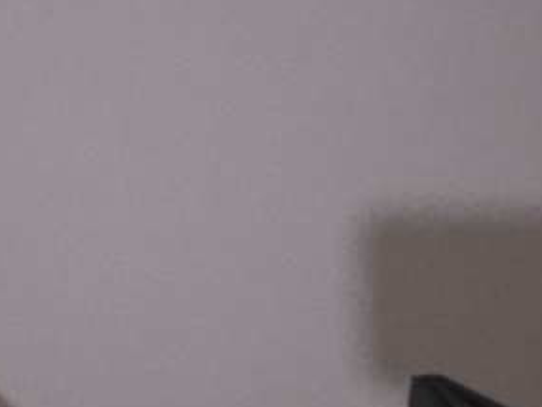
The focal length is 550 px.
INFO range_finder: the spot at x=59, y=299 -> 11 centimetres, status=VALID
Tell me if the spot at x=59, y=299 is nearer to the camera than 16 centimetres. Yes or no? yes
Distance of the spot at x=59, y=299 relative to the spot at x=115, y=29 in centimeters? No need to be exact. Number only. 6
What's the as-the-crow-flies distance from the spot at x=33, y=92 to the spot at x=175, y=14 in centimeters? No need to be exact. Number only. 3
